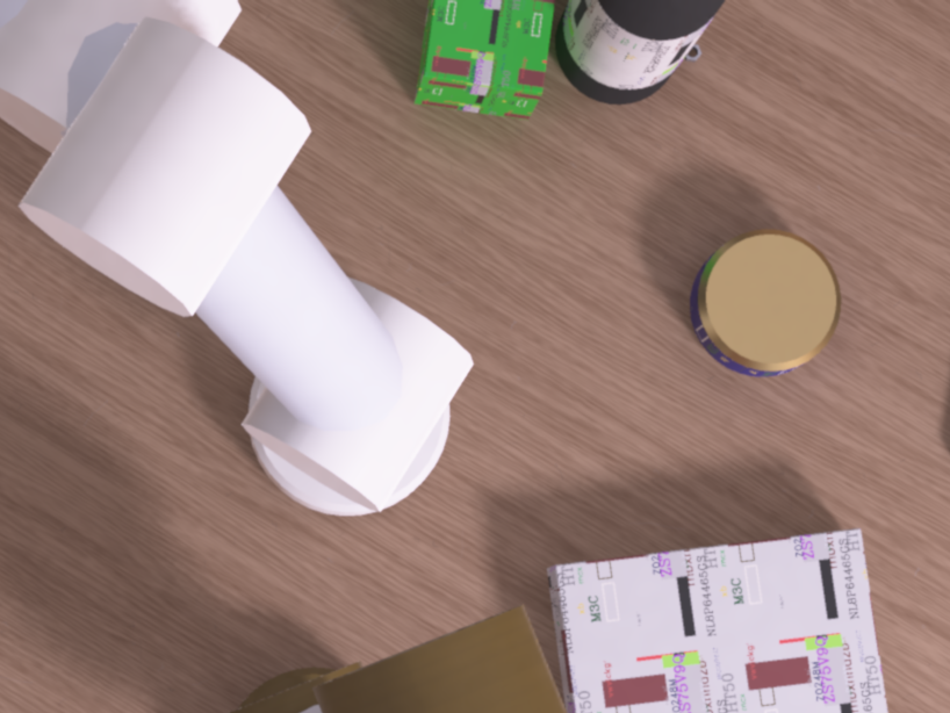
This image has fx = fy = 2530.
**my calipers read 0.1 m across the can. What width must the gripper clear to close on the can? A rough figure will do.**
0.1 m

